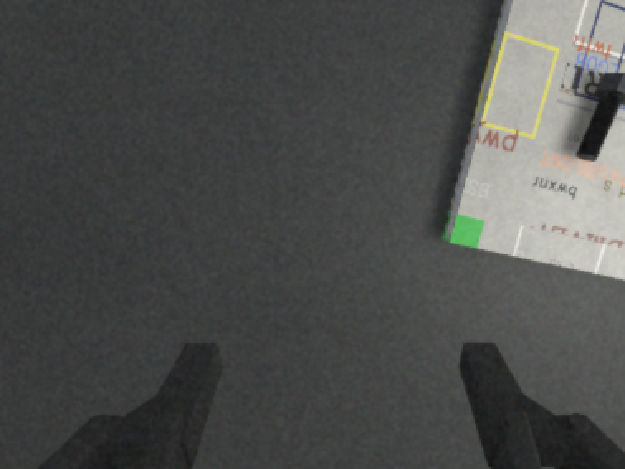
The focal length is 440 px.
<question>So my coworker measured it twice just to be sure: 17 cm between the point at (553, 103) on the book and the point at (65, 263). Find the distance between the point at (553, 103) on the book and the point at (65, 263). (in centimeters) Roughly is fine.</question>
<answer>17 cm</answer>
